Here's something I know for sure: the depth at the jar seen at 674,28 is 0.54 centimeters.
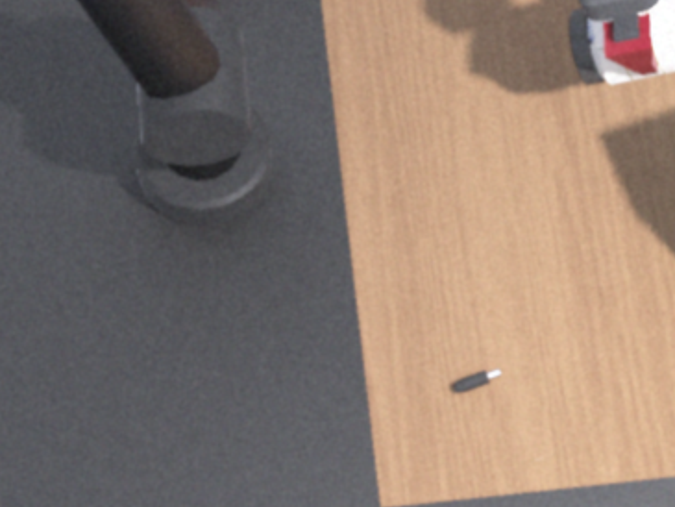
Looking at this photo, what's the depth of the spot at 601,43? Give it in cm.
165 centimeters
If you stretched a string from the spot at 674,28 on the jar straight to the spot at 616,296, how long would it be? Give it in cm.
22 centimeters
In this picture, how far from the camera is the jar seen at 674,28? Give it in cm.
That 0.54 centimeters doesn't fit this picture. I'd estimate 164 centimeters.
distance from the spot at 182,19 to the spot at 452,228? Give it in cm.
31 centimeters
